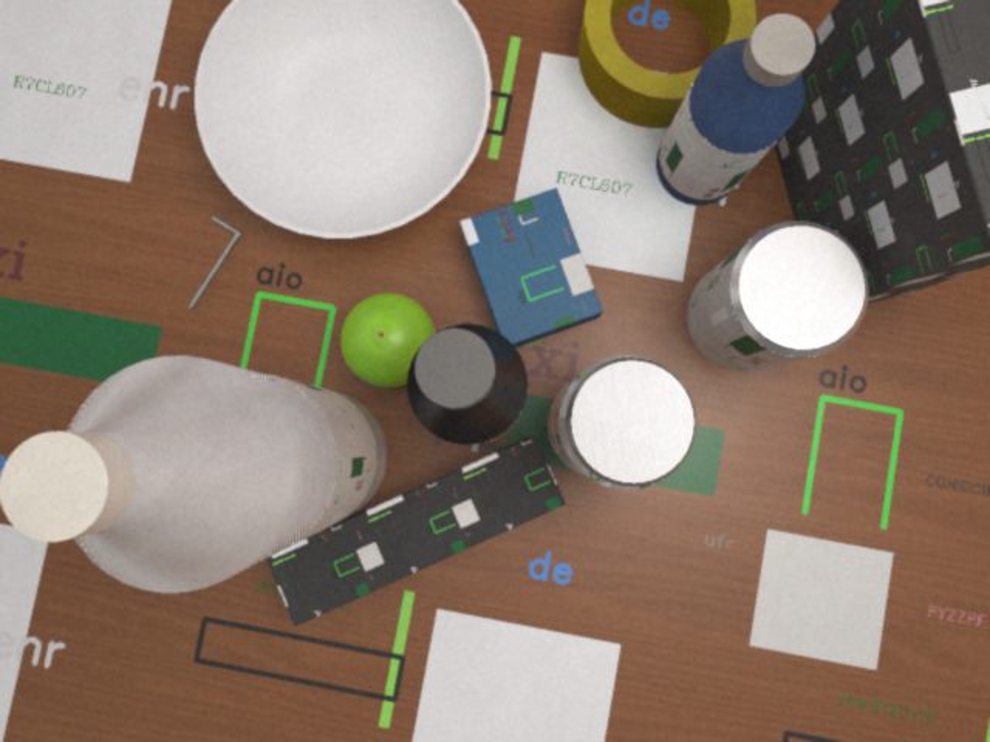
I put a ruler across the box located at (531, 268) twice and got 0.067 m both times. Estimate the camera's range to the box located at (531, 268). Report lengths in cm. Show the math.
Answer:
Actual size = 6.7 cm (from the question)
Edge pixels: (481, 286), (579, 252)
Size in the image = √((579 - 481)² + (286 - 252)²) = 104 px
Focal length ≈ 790 px
Depth = focal length × actual size / size in the image = 790 × 6.7 / 104 = 50.9 cm
